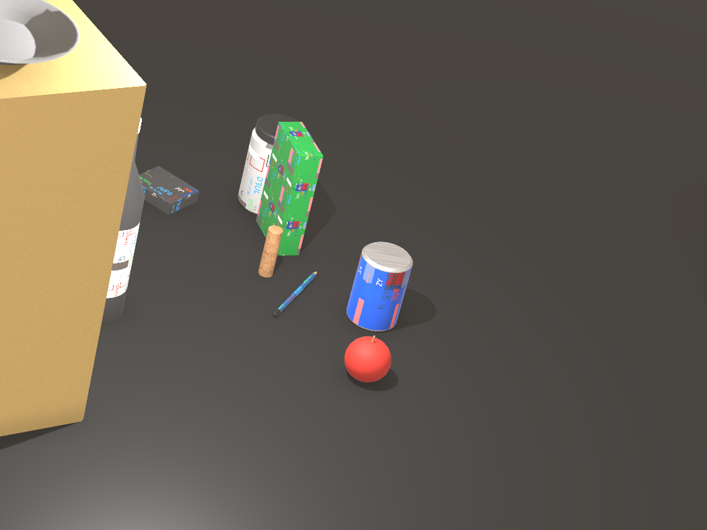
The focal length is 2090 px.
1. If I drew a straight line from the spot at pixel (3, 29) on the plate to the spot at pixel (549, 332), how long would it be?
Around 1.02 metres
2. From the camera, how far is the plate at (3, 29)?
Around 2.43 metres
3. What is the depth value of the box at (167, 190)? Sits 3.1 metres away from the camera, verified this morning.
3.1 metres
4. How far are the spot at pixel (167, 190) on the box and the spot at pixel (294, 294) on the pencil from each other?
Around 0.28 metres
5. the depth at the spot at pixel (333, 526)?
Around 2.57 metres
